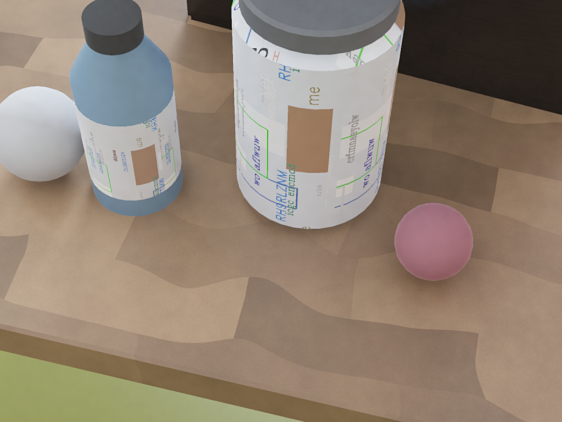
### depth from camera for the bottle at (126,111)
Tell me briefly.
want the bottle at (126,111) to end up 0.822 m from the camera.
0.49 m from the camera.

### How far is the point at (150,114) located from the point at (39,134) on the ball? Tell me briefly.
Roughly 0.075 m.

